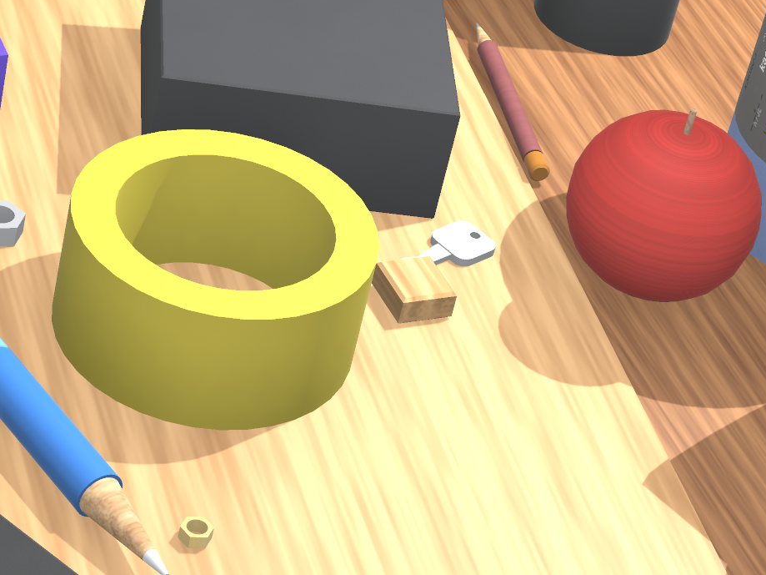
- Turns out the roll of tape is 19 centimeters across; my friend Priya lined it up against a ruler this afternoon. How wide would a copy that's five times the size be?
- 95 centimeters
